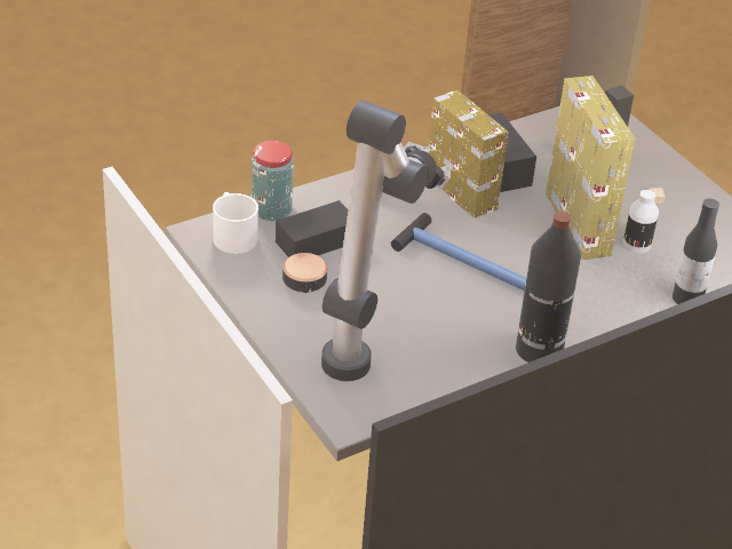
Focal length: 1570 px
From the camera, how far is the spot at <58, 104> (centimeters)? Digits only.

498

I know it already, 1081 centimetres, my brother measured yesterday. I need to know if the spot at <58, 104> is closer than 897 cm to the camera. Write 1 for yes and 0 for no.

0

